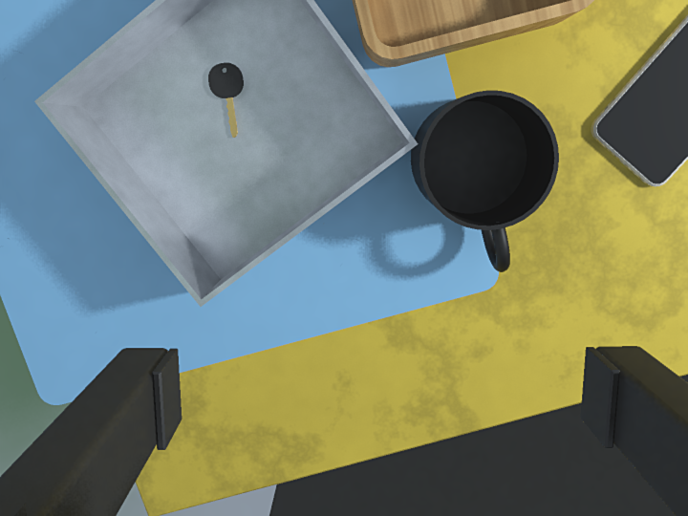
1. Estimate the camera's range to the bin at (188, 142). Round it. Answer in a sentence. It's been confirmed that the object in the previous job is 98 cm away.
Measured from the camera, the bin at (188, 142) is 51 cm away.
